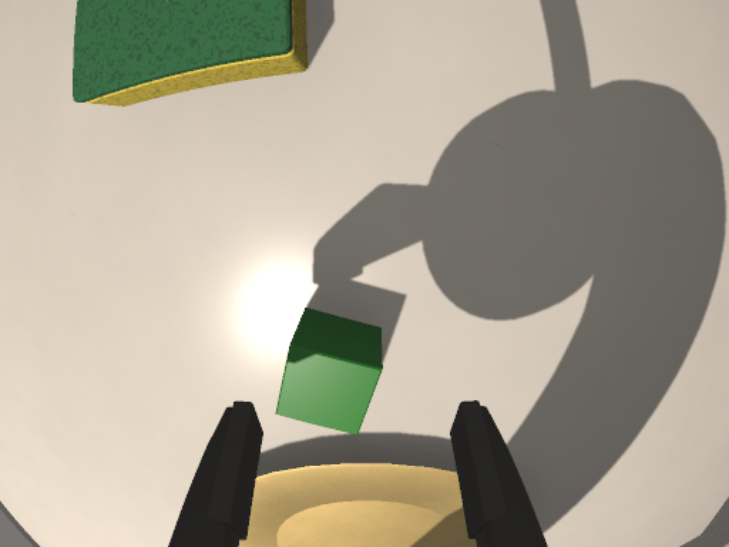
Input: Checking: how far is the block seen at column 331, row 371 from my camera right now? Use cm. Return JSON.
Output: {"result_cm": 13.2}
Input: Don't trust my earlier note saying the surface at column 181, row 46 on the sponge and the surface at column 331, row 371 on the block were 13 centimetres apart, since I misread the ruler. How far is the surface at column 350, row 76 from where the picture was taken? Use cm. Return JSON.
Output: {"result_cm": 13.1}
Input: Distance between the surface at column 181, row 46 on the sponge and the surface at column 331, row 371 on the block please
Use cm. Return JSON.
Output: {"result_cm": 12.5}
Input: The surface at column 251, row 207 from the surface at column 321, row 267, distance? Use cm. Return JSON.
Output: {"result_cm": 3.9}
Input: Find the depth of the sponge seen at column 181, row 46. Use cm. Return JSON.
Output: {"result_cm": 9.6}
